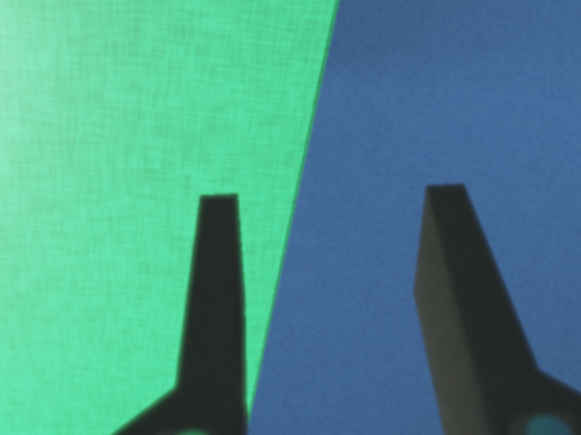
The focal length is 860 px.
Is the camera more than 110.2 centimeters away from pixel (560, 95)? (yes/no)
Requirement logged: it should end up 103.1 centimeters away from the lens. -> yes
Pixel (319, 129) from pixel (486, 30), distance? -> 28.7 centimeters
